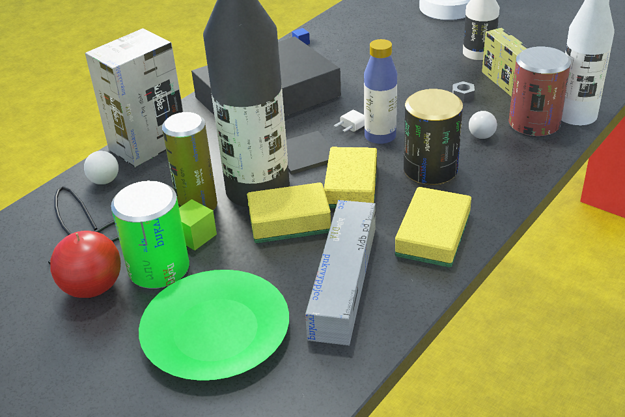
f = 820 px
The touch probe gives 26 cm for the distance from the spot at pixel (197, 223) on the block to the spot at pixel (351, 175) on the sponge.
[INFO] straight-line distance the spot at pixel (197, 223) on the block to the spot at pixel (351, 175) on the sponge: 26 cm
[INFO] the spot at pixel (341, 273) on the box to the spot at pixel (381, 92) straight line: 40 cm
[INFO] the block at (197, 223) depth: 122 cm
